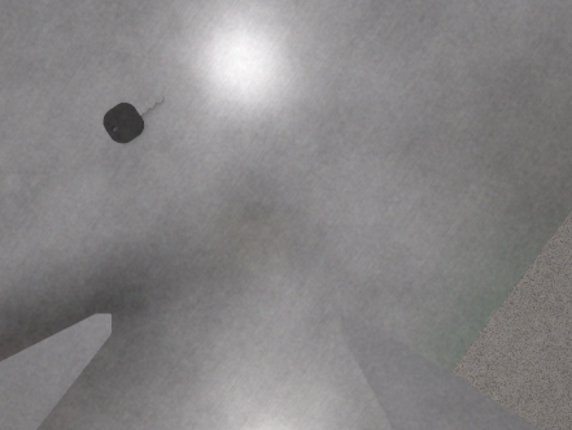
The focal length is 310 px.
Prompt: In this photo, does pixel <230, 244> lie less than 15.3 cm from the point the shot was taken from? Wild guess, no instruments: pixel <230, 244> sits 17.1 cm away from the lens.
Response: No.

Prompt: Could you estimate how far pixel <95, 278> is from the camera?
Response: 20.6 cm.

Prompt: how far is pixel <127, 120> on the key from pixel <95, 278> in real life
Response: 11.4 cm.

